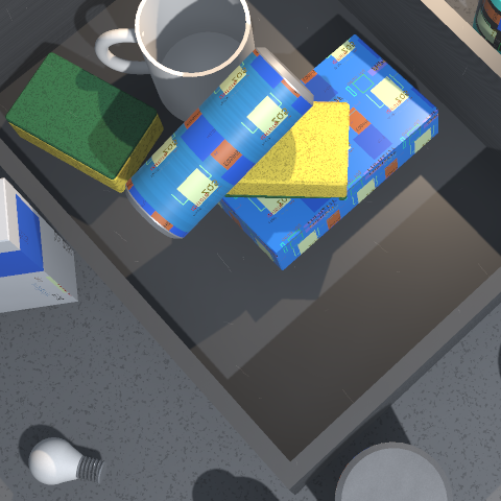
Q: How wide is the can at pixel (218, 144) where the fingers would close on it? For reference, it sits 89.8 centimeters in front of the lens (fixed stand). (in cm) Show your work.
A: Distance from the camera = 89.8 cm (given)
Endpoints: (189, 117), (246, 172)
Apparent size = sqrt((246 - 189)**2 + (172 - 117)**2) = 79 px
Focal length ~ 1070 px
True size = distance from the camera * apparent size / focal length = 89.8 * 79 / 1070 = 6.6 cm
